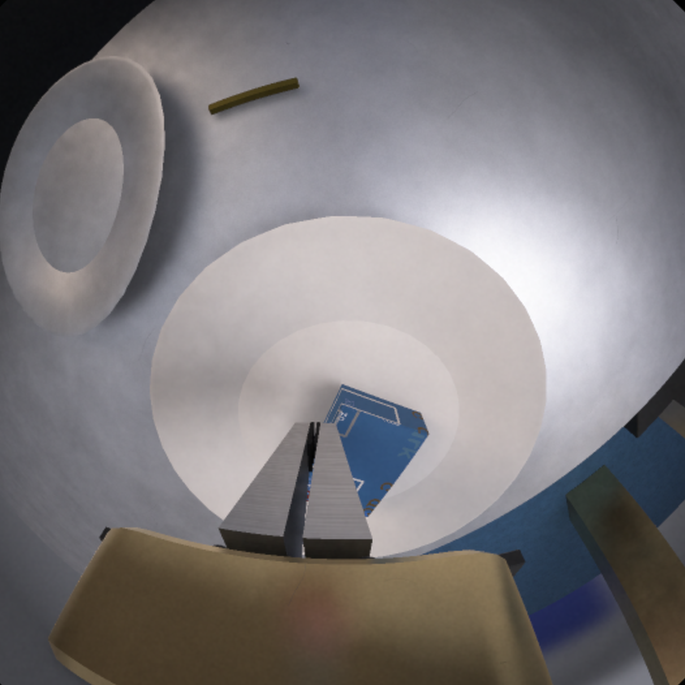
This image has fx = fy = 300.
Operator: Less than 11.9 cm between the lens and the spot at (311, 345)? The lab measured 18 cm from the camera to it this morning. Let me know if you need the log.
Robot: no
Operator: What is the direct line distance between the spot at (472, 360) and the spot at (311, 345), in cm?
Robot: around 10.1 cm
